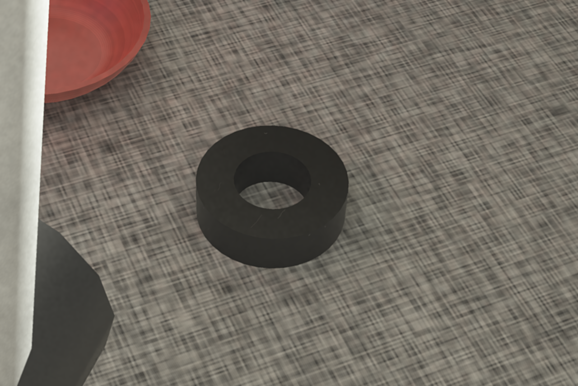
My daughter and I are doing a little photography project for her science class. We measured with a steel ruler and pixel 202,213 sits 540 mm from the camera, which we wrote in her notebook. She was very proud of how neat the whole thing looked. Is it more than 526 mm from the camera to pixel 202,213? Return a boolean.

true

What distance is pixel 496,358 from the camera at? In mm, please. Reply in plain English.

Along the camera's viewing axis, pixel 496,358 is 512 mm out.

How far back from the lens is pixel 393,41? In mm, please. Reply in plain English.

Pixel 393,41 is at a depth of 641 mm.

